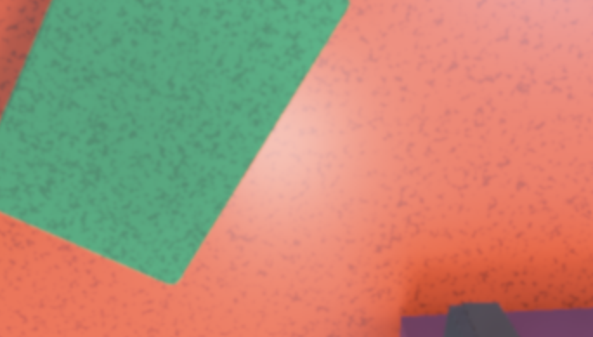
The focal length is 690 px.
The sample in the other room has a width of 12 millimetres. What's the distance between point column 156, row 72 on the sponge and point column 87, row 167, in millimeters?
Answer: 34 mm.
